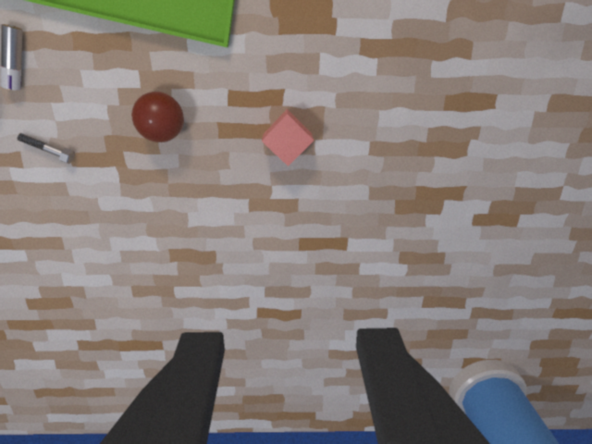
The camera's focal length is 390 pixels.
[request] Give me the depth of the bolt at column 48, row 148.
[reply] approximately 36 cm
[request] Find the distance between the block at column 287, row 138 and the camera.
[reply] approximately 34 cm
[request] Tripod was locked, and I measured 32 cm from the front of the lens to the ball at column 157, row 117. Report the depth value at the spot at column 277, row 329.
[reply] approximately 46 cm
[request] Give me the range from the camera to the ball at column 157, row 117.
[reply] 32 cm
